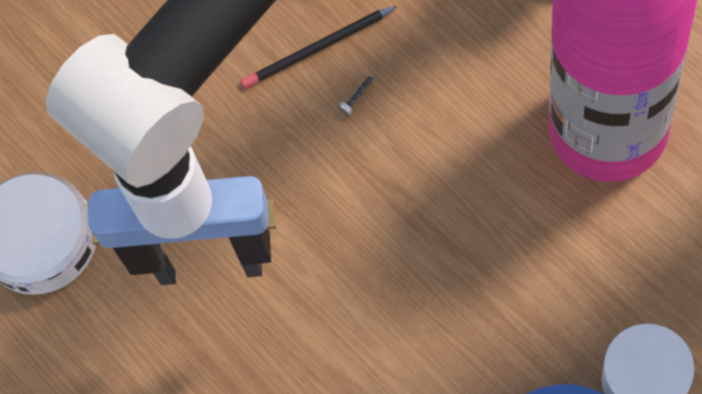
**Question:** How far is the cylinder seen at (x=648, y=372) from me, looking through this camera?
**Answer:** 1.066 meters

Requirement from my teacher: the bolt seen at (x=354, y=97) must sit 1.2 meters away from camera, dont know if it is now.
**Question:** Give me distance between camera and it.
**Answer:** 1.193 meters

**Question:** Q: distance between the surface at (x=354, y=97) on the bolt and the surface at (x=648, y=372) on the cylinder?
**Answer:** 0.301 meters

